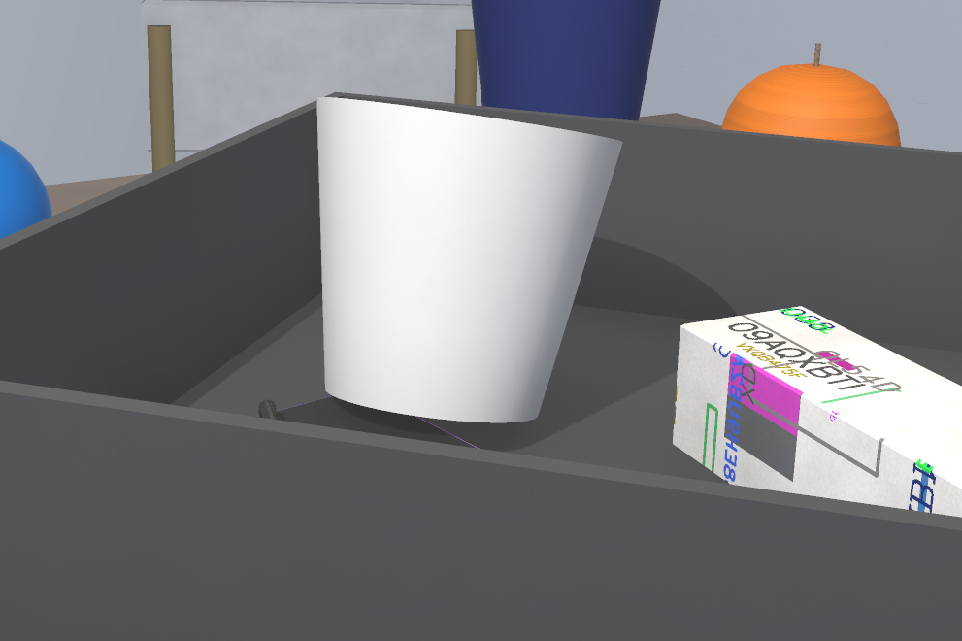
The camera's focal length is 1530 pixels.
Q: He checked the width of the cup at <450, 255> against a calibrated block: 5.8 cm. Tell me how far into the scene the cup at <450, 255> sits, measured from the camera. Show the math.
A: Real size ≈ 5.8 cm (given)
Edges: (321, 247), (578, 284)
Apparent size = √((578 − 321)² + (284 − 247)²) = 260 px
Depth = focal length × real size ÷ apparent size = 1530 × 5.8 ÷ 260 = 34.1 cm
